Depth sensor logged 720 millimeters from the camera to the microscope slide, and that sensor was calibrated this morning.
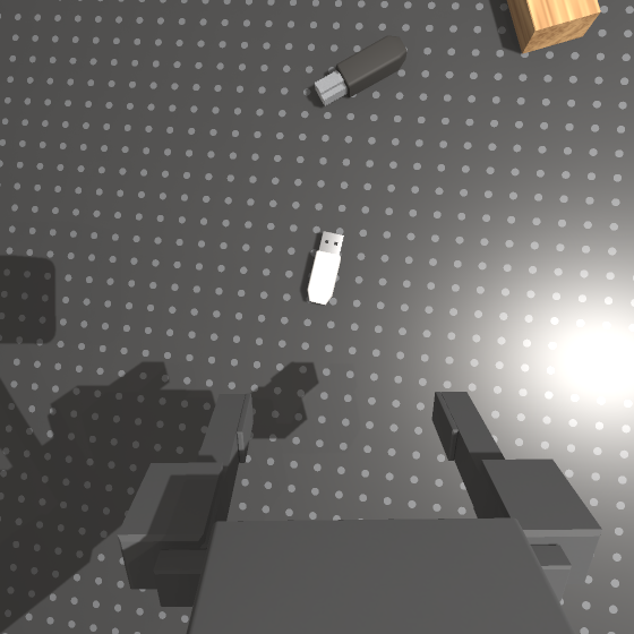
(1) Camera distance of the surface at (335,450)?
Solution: ~259 millimeters
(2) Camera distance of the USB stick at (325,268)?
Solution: ~255 millimeters
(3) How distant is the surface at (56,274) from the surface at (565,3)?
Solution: ~324 millimeters
